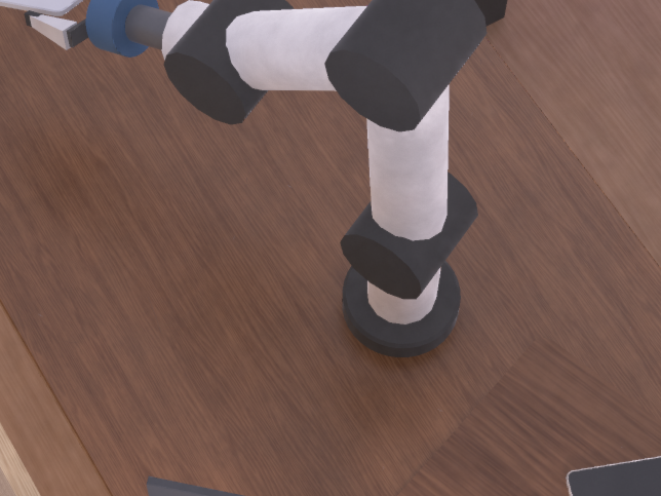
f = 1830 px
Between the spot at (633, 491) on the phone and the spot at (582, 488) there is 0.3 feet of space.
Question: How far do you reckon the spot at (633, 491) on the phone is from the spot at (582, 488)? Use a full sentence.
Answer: The 3D distance between the spot at (633, 491) on the phone and the spot at (582, 488) comes to 0.3 feet.

